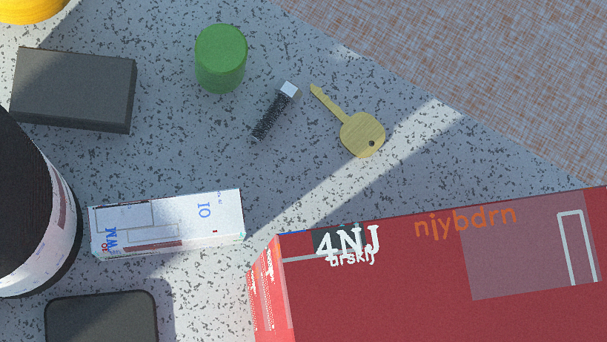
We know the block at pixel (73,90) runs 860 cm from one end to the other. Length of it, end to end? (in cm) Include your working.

860 cm can't be right, so I'll go by the picture.
Distance ≈ 70.6 cm
Opposite edges: (13, 83), (133, 97)
Apparent size = √((133 − 13)² + (97 − 83)²) = 121 px
Focal length ≈ 1140 px
Actual size = distance × apparent size / focal length = 70.6 × 121 / 1140 = 7.5 cm
